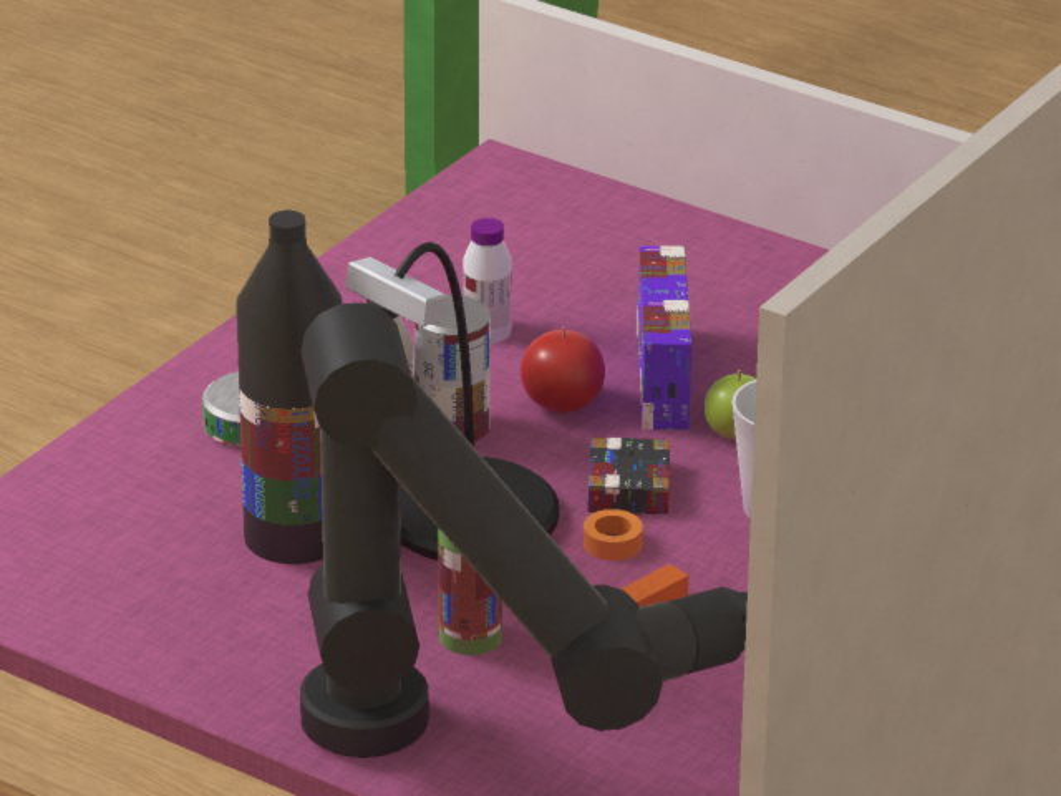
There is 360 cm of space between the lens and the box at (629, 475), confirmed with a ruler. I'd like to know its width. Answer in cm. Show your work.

Distance = 360.0 cm, as given
Edge pixels: (589, 475), (668, 475)
Apparent size = 668 - 589 = 79 px
Focal length: about 4220 px
True size = distance * apparent size / focal length = 360.0 * 79 / 4220 = 6.7 cm
